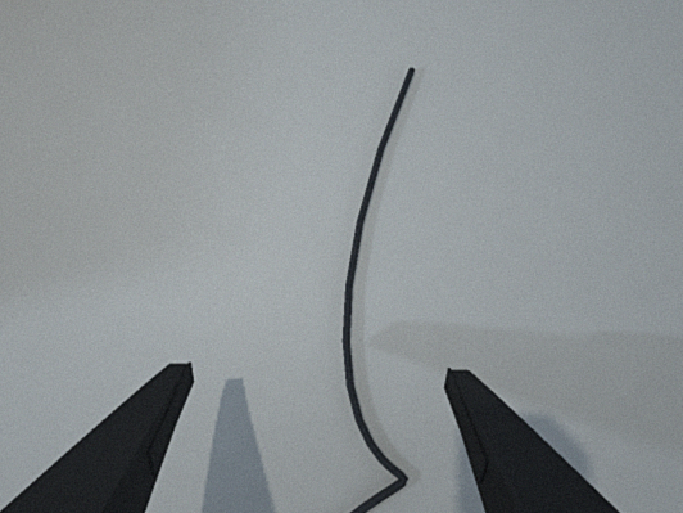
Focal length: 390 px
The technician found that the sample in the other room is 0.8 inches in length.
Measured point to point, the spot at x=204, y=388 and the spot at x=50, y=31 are 9.3 inches apart.
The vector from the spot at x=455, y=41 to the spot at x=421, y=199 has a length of 3.9 inches.
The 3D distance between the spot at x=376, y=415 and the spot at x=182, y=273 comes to 4.5 inches.
